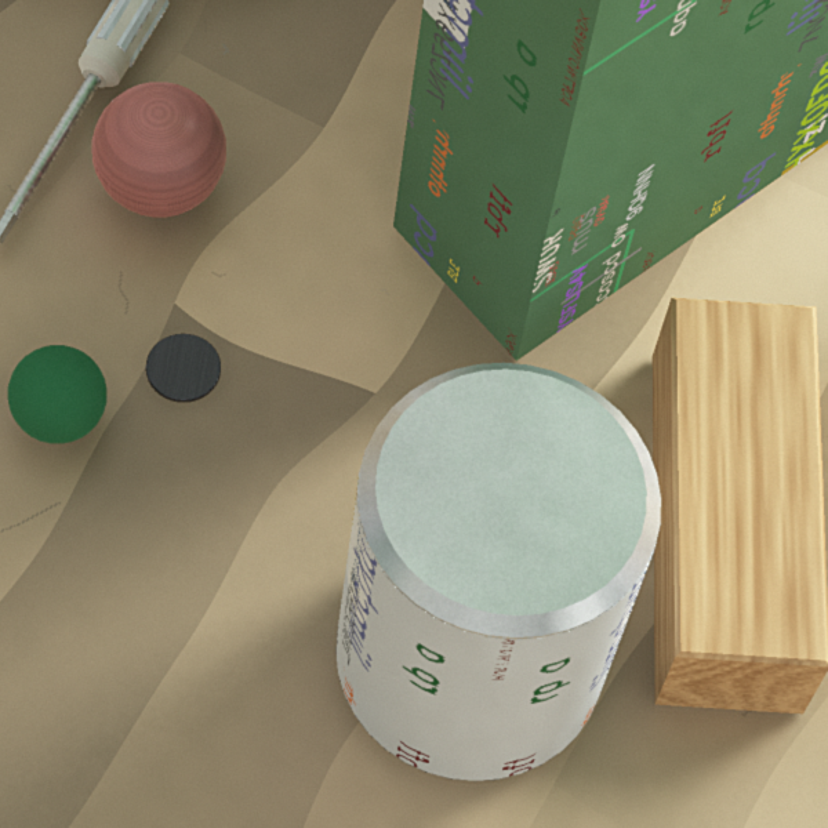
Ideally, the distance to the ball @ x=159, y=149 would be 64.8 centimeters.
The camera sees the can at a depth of 66 centimeters.
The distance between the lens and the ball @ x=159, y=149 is 79.6 centimeters.
